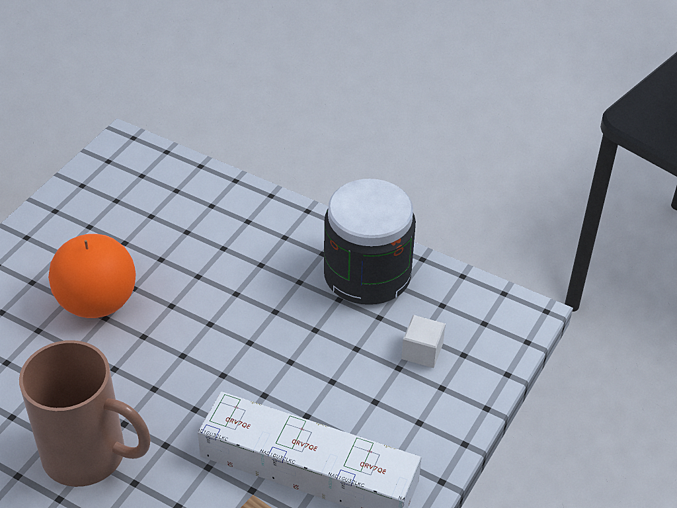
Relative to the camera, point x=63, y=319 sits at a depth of 1196 millimetres.
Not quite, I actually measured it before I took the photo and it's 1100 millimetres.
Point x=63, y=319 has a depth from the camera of 1100 millimetres.
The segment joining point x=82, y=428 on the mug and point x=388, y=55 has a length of 1818 millimetres.
